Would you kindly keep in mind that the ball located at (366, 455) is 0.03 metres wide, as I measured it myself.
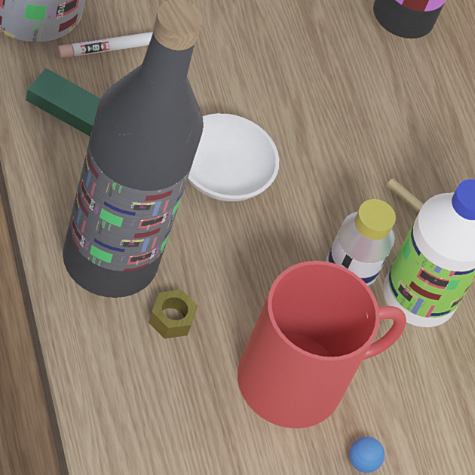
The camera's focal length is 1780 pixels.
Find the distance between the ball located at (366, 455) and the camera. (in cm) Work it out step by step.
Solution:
Real span = 3.0 cm (your figure)
Opposite edges: (349, 454), (384, 454)
Span in pixels = 384 - 349 = 35 px
Distance from the camera = focal length * real span / span in pixels = 1780 * 3.0 / 35 = 152.6 cm
